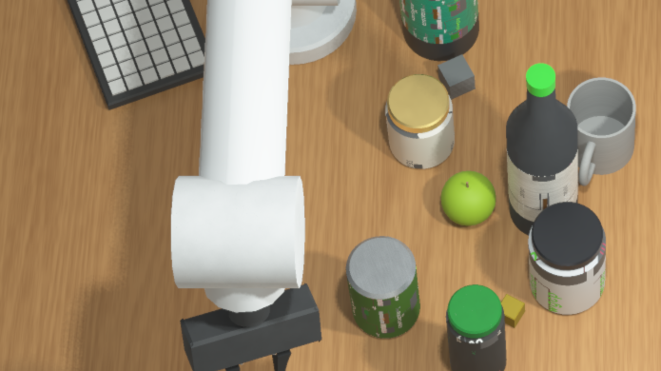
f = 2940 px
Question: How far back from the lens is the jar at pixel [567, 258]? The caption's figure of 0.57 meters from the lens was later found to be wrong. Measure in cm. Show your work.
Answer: Physical size ≈ 8.1 cm
Opposite edges: (529, 258), (605, 258)
Apparent size = 605 − 529 = 76 px
Distance = focal length × physical size ÷ apparent size = 2940 × 8.1 ÷ 76 = 313.3 cm
